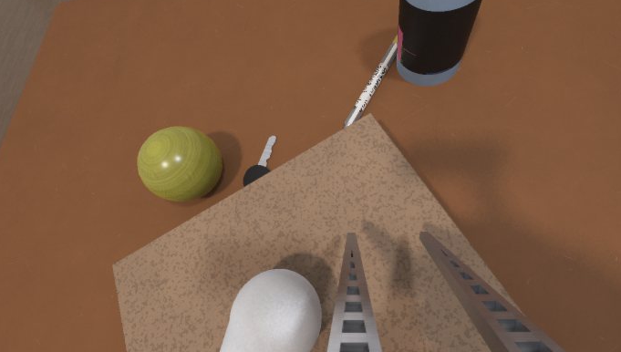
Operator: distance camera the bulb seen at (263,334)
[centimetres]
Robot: 12.3 centimetres.
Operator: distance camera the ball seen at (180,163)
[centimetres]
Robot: 21 centimetres.
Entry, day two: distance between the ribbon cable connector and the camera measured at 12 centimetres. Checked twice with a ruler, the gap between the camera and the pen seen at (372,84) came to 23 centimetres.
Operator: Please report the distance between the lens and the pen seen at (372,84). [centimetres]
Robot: 23 centimetres.
